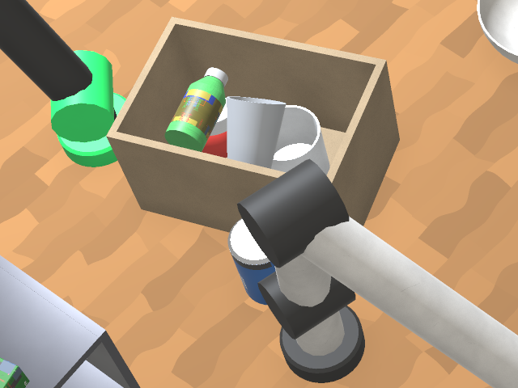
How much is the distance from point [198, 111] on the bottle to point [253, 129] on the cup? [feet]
0.3
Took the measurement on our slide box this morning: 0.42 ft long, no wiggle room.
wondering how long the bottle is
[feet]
0.4
